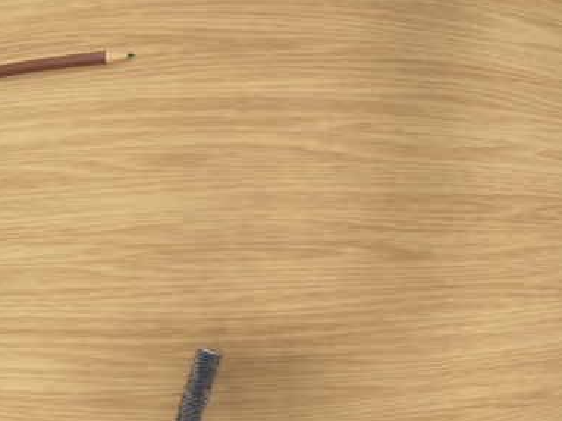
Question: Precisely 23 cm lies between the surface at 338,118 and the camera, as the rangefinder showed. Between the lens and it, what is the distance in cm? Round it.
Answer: It's 23 cm, as stated.

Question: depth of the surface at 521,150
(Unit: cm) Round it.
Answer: It's 25 cm away.

